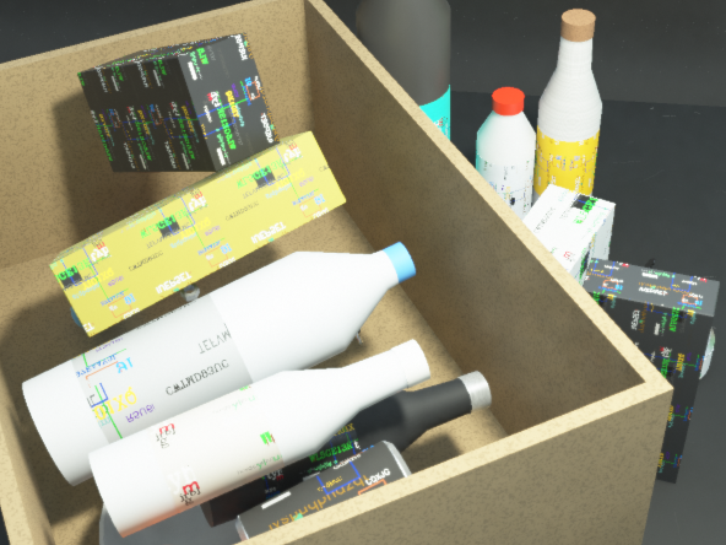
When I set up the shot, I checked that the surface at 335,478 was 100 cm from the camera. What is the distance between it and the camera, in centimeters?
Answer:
100
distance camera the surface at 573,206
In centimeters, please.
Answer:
139.4
